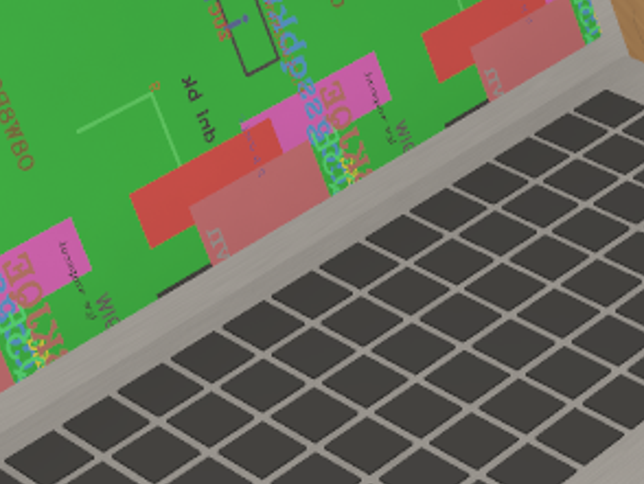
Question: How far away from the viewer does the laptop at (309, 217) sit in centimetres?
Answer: 67.8 centimeters

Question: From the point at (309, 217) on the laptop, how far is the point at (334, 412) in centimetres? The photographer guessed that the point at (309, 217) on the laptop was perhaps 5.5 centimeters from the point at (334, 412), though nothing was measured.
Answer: 8.4 centimeters

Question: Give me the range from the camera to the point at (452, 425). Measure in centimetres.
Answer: 60.5 centimeters

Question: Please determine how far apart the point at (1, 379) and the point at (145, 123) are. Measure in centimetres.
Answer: 8.2 centimeters

